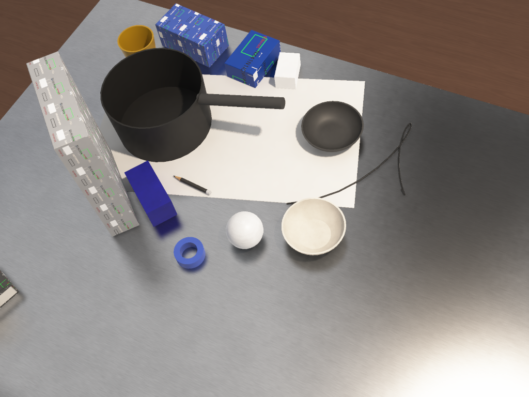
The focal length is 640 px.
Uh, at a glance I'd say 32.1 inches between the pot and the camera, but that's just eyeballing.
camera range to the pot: 53.5 inches
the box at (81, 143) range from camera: 38.4 inches
